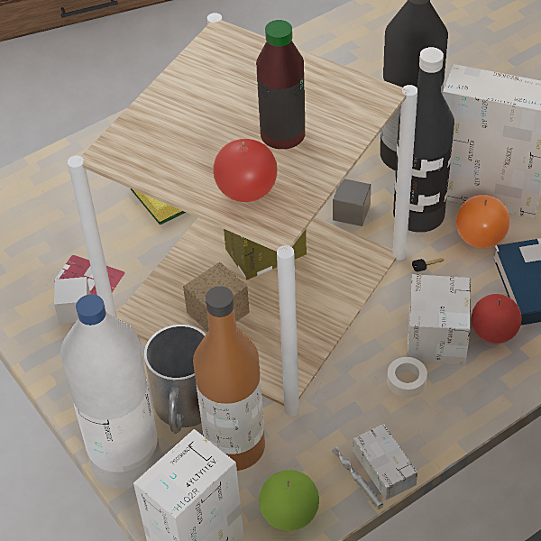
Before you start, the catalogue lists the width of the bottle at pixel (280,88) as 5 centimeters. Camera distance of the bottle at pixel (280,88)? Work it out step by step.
True size ≈ 5.0 cm (from the question)
Edges: (258, 85), (304, 83)
Size in pixels = √((304 − 258)² + (85 − 83)²) = 46 px
Focal length ≈ 1270 px
Depth = focal length × true size / size in pixels = 1270 × 5.0 / 46 = 138.0 cm
